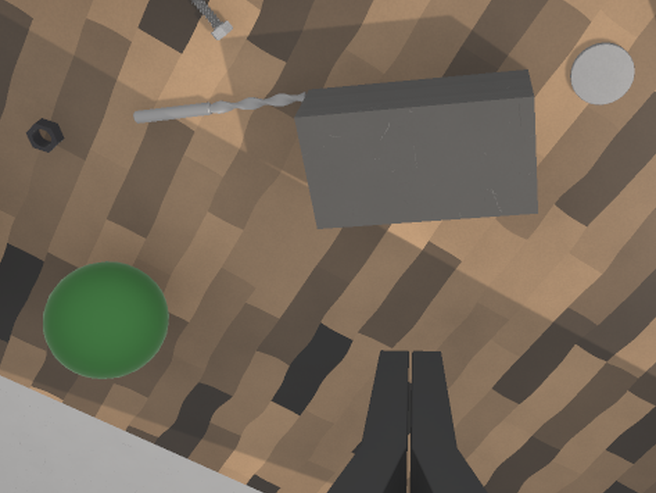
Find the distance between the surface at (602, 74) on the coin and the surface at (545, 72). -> about 18 mm
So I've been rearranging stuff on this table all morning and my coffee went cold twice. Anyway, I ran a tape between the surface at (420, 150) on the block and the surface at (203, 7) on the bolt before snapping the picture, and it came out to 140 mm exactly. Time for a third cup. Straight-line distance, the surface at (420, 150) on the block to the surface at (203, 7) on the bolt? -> 140 mm
